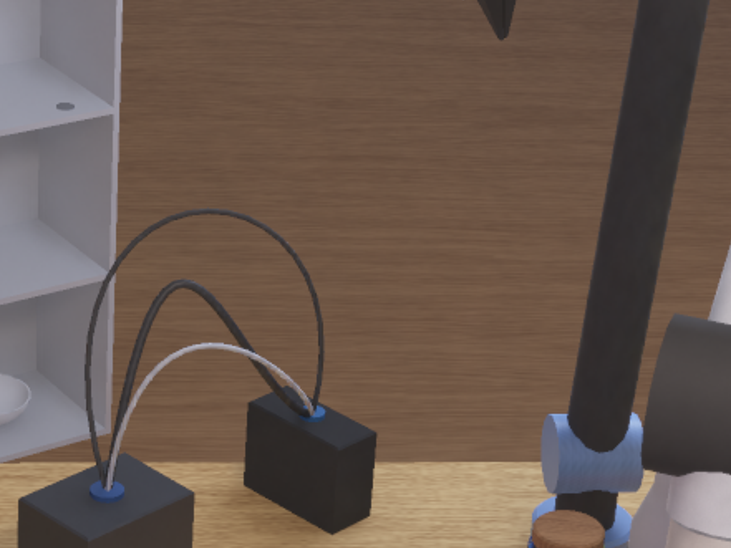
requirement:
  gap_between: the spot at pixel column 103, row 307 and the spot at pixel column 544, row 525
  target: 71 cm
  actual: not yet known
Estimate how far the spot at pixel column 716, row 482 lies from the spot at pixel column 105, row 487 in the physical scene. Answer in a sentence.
As the crow flies, the spot at pixel column 105, row 487 to the spot at pixel column 716, row 482 is 81 cm.

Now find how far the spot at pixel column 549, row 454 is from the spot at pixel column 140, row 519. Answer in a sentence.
In the real scene, the spot at pixel column 140, row 519 and the spot at pixel column 549, row 454 are separated by 39 cm, point to point.

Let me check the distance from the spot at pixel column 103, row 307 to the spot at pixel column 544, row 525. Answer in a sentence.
The Euclidean distance from the spot at pixel column 103, row 307 to the spot at pixel column 544, row 525 measures 164 cm.

